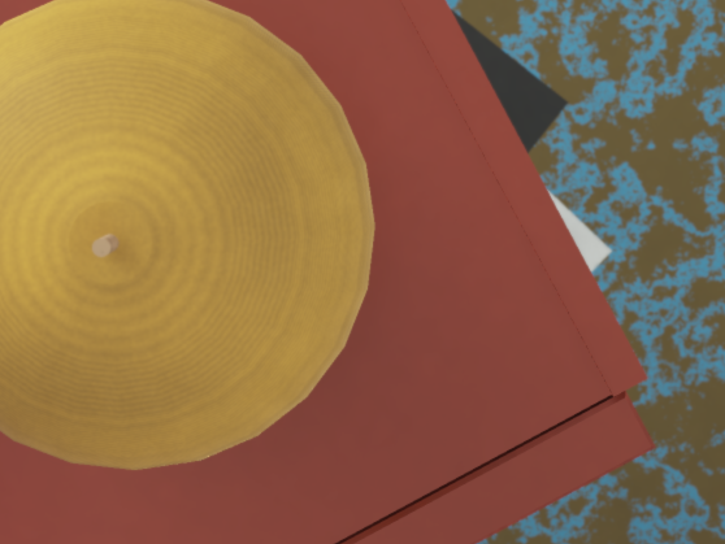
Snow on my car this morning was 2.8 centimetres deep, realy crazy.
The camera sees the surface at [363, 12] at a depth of 24.6 centimetres.
